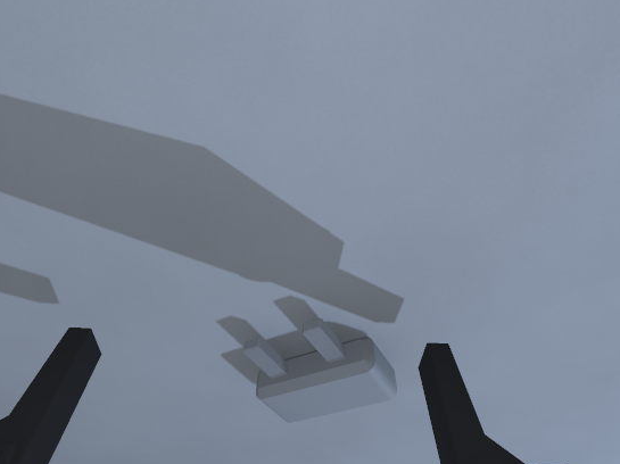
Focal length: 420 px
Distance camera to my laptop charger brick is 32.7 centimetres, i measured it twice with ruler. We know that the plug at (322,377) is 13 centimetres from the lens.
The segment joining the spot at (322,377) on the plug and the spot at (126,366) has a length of 7.3 centimetres.
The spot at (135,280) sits 12 centimetres from the camera.
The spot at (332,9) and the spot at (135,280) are 8.9 centimetres apart.
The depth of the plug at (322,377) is 13 centimetres.
